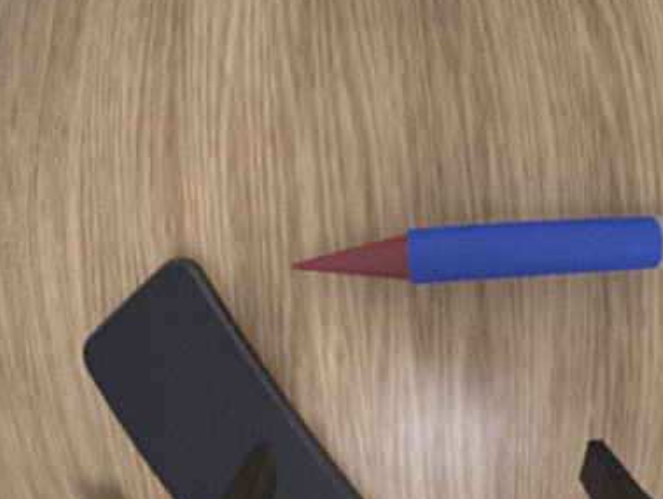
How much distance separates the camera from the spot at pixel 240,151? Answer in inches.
6.3
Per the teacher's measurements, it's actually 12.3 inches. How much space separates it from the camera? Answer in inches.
12.3
